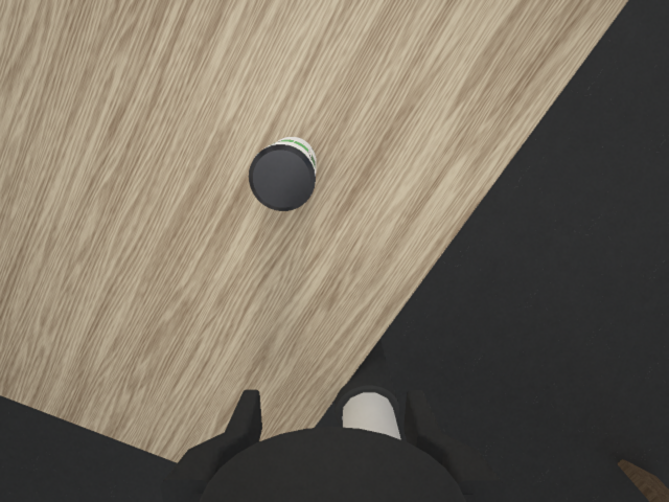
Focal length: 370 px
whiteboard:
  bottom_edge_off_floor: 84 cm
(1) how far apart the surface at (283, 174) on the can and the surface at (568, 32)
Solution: 34 cm
